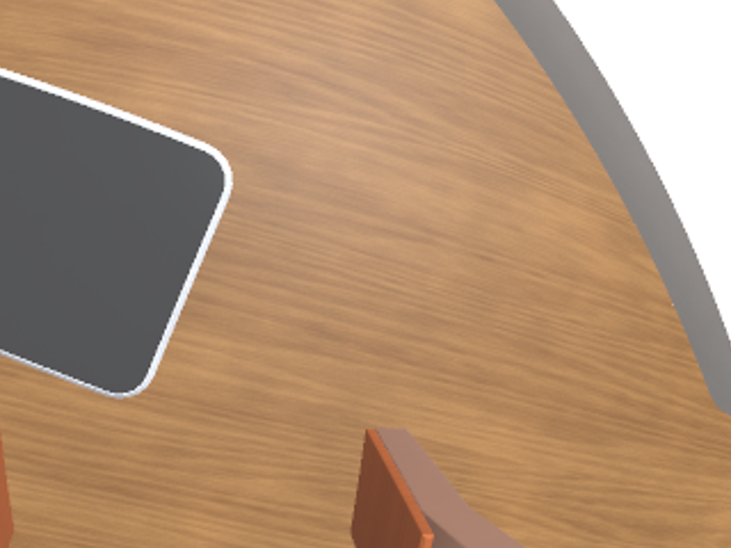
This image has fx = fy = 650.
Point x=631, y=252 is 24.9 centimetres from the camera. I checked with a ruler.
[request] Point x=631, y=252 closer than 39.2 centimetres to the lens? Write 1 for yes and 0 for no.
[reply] 1
